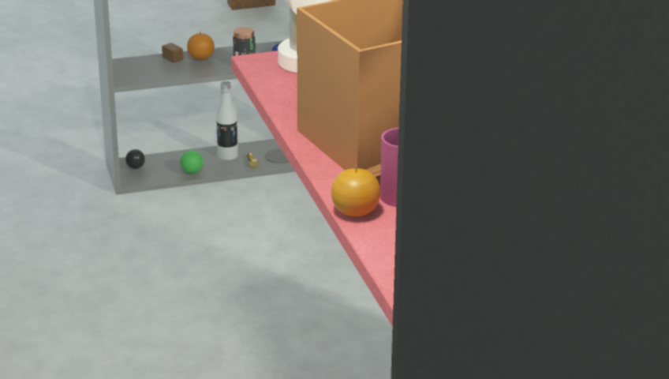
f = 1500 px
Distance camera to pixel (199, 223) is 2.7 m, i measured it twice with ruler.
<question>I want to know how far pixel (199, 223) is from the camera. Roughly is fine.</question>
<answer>2.7 m</answer>
